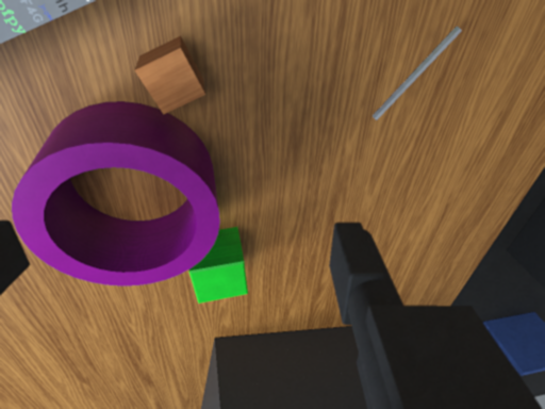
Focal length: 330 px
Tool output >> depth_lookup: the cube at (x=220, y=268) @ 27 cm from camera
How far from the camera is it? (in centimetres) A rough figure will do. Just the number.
27
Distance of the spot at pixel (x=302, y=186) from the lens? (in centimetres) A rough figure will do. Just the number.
29
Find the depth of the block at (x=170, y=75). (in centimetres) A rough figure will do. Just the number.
18
